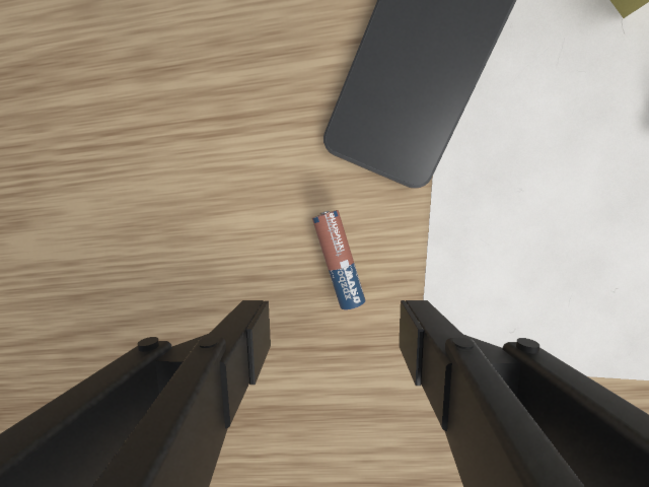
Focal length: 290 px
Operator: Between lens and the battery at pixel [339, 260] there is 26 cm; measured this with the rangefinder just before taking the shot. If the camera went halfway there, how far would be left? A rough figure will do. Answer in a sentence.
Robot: It works out to 13 cm.
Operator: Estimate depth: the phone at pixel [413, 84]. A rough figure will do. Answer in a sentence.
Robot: That's 25 cm.
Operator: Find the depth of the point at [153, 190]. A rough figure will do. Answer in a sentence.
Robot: The camera is 29 cm from the point at [153, 190].
